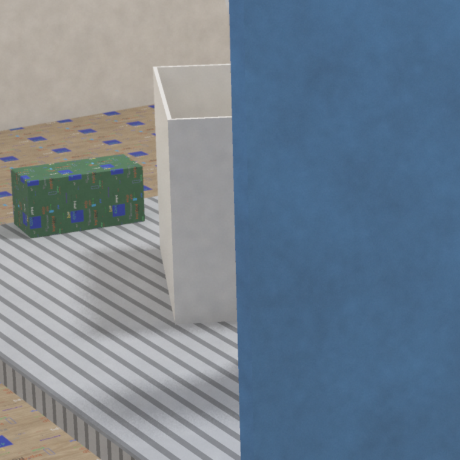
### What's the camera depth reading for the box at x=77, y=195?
The camera is 2.12 meters from the box at x=77, y=195.

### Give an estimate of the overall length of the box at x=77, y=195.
Around 0.16 meters, longest side.

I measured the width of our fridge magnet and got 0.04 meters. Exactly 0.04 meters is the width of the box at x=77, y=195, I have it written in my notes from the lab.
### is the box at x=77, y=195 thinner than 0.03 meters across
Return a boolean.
False

